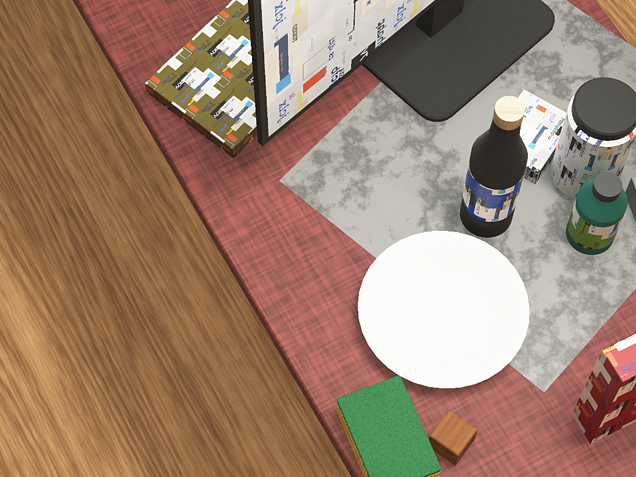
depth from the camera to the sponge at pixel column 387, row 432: 154 cm
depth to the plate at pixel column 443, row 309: 164 cm
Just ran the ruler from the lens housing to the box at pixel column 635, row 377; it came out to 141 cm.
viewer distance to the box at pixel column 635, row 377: 141 cm
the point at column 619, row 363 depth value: 141 cm
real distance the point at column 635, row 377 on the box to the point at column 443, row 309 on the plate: 28 cm
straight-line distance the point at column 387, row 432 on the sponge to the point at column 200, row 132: 43 cm
